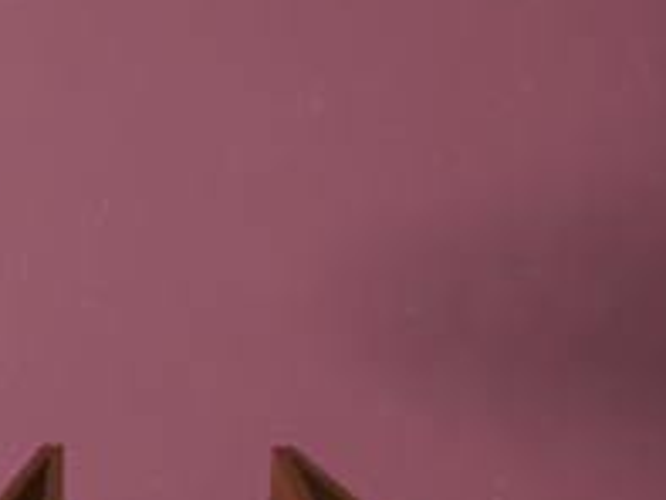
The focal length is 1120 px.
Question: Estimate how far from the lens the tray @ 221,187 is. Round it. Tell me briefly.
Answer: Close to 26 cm.

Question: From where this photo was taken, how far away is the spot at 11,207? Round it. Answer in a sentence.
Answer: The depth is 25 cm.

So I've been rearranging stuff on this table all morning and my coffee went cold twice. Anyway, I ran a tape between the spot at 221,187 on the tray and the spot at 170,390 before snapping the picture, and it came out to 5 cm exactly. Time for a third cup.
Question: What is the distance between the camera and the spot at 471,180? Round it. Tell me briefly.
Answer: Depth: 27 cm.

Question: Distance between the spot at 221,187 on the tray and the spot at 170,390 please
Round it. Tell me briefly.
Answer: Straight line: 5 cm.

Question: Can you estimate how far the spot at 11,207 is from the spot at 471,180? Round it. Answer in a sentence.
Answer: It comes to 10 cm.

